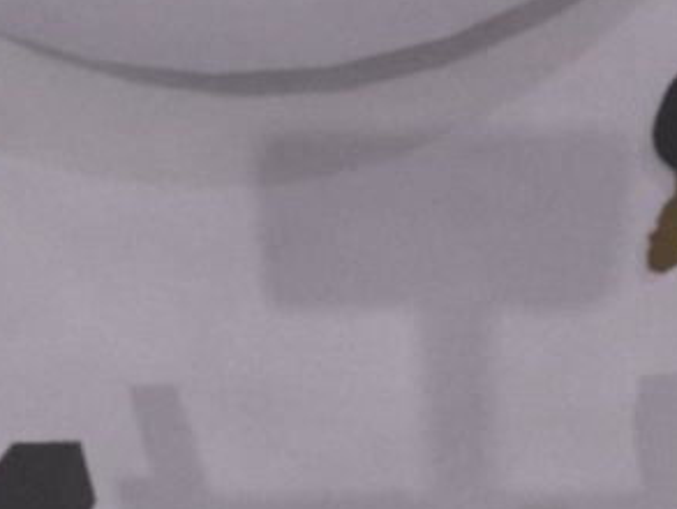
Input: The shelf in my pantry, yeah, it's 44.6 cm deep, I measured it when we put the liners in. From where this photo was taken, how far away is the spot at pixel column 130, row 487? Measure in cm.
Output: 16.9 cm
